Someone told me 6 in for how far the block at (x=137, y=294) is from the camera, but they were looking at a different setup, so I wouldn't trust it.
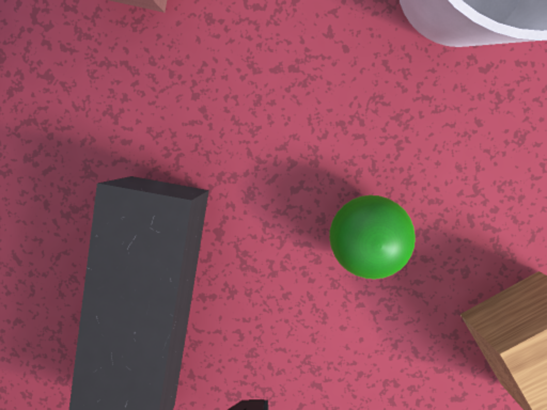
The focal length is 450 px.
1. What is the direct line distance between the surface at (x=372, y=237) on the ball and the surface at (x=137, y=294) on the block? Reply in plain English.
The Euclidean distance from the surface at (x=372, y=237) on the ball to the surface at (x=137, y=294) on the block measures 4 in.
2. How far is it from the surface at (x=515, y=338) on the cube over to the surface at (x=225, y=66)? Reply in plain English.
The straight-line distance between the surface at (x=515, y=338) on the cube and the surface at (x=225, y=66) is 7 in.
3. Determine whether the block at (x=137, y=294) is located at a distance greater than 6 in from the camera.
Yes
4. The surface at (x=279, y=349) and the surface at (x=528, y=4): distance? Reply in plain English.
Going straight from the surface at (x=279, y=349) to the surface at (x=528, y=4) covers 8 in.
